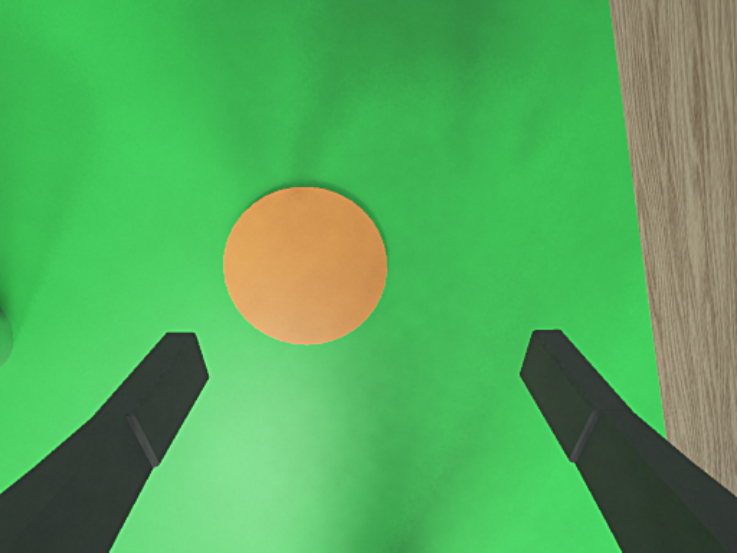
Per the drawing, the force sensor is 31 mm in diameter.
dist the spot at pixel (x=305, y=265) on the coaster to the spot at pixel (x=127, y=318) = 102 mm
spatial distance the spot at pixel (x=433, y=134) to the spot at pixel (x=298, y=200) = 84 mm
